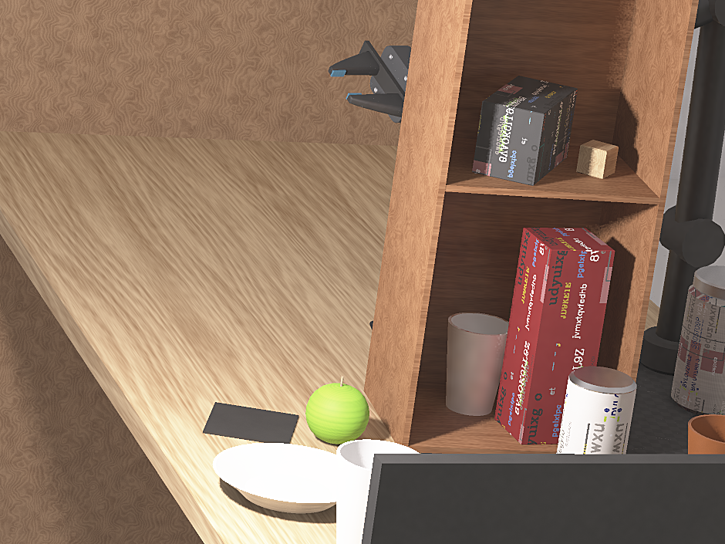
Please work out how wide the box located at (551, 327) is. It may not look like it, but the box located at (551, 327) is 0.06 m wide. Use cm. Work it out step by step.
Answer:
True span ≈ 6.0 cm (your figure)
Answer: 6.0 cm
